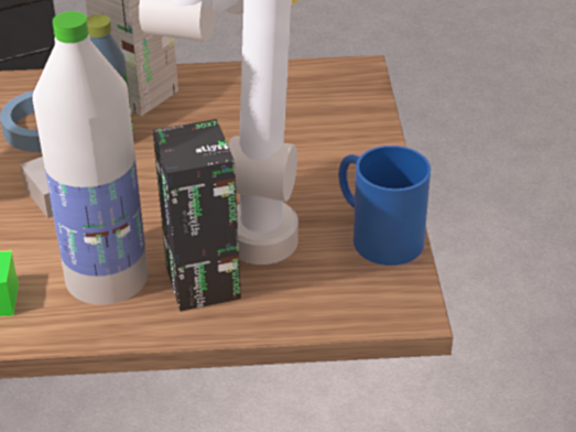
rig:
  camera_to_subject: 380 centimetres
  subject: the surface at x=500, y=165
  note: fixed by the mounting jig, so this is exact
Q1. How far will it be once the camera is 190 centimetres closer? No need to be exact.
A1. 190 centimetres

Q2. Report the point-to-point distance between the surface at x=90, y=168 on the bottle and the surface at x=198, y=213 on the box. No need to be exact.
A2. About 15 centimetres

